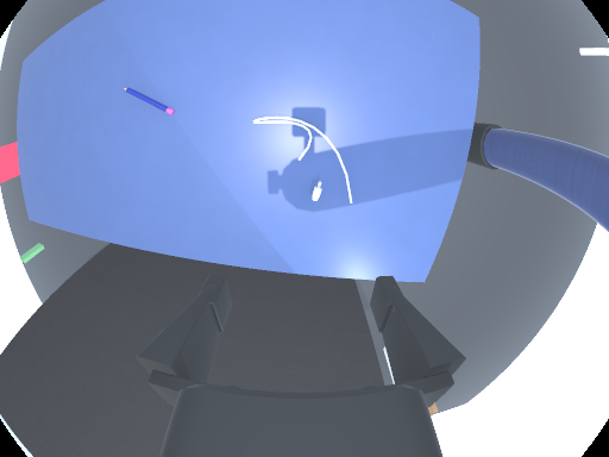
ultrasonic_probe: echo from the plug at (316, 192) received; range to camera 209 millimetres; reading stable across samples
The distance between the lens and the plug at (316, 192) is 209 millimetres.
